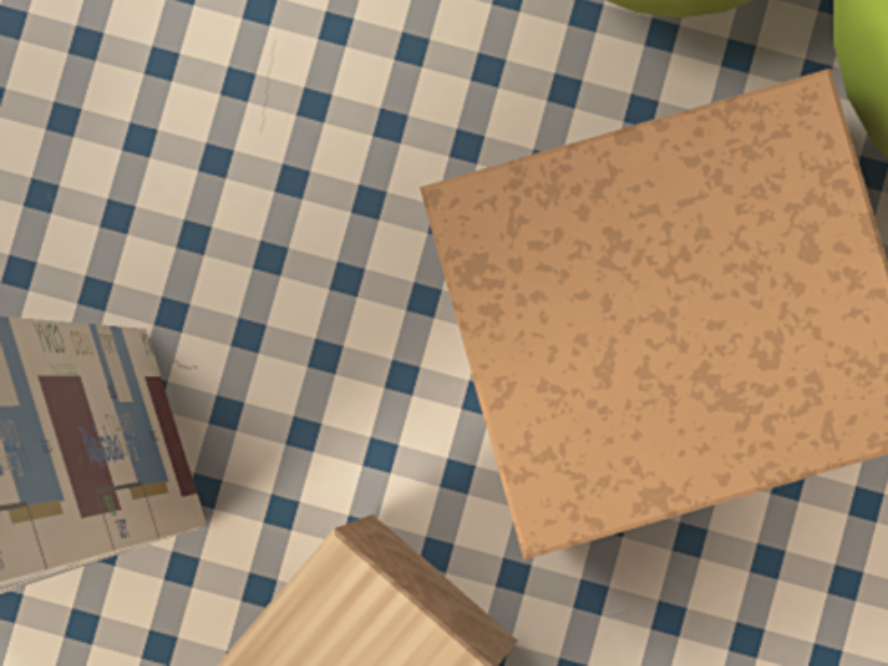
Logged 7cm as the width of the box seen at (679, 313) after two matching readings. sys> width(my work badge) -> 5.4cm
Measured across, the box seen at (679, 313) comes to 7cm.
